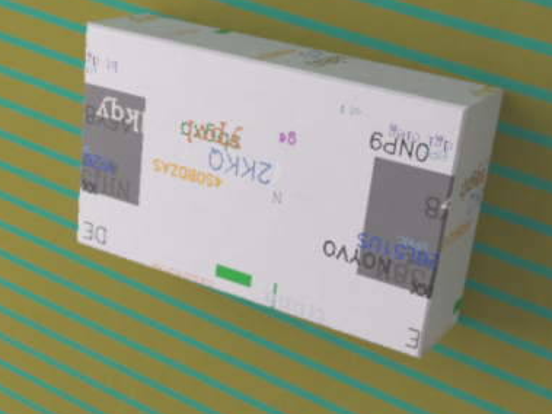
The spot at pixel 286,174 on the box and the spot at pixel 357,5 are 5 centimetres apart.
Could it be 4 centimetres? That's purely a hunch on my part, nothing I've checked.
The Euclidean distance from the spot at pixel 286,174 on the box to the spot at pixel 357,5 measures 5 centimetres.
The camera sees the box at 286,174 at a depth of 28 centimetres.
